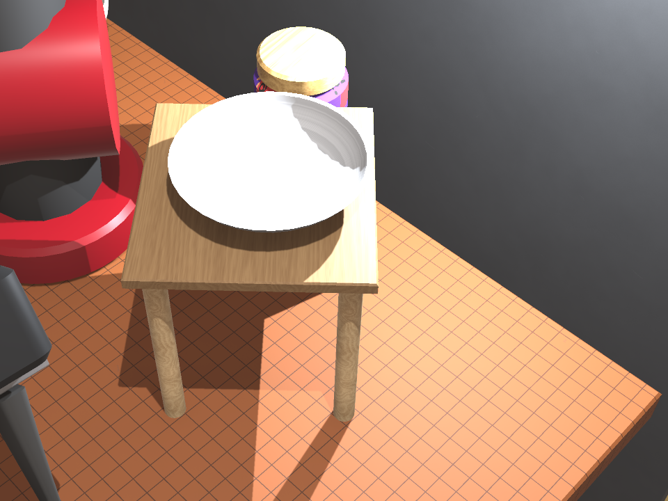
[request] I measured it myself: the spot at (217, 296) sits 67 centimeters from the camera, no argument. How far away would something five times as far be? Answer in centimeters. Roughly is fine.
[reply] 335 centimeters
